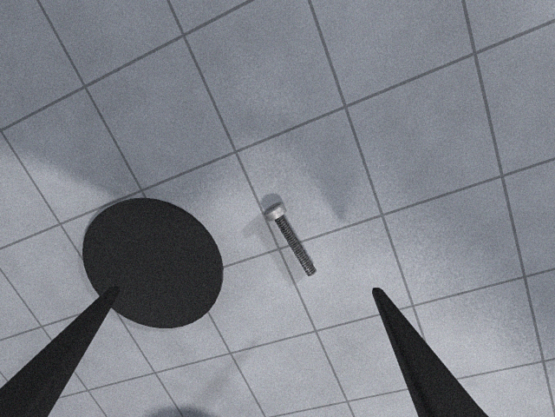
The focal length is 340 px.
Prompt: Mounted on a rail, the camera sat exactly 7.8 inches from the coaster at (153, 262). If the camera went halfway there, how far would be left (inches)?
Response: 3.9 inches

